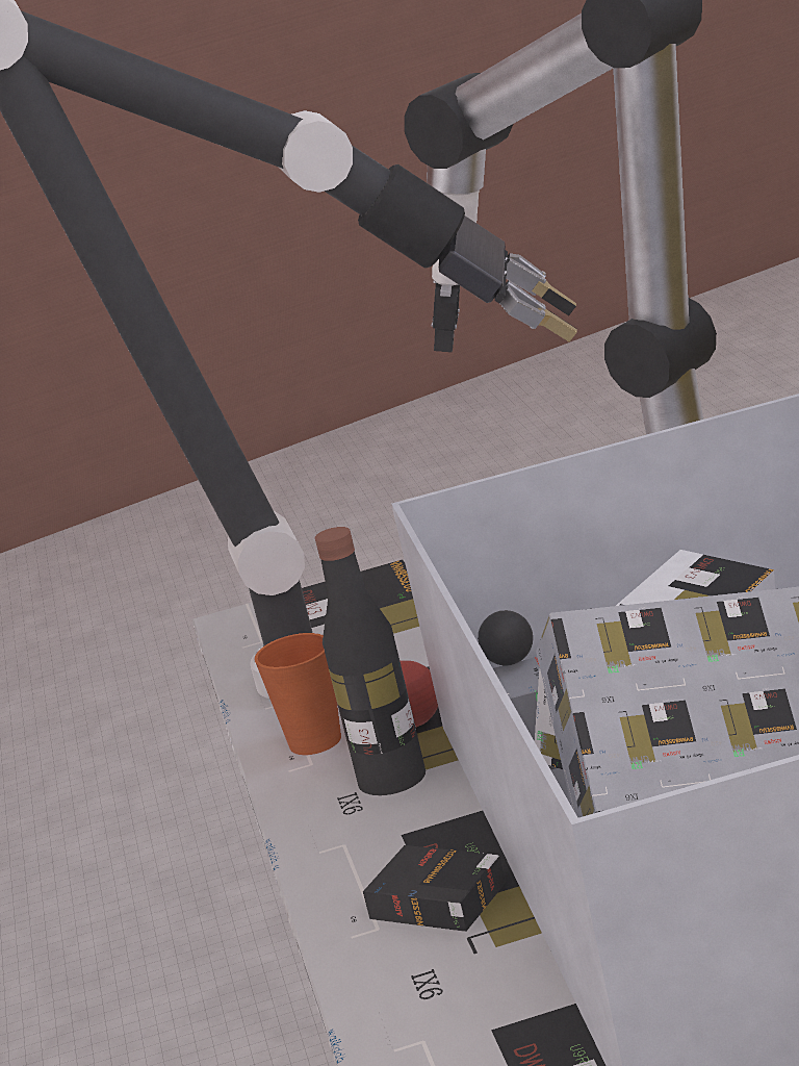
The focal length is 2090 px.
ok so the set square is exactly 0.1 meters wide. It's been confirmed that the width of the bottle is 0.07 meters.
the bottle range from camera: 2.09 meters
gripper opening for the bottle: 0.07 meters
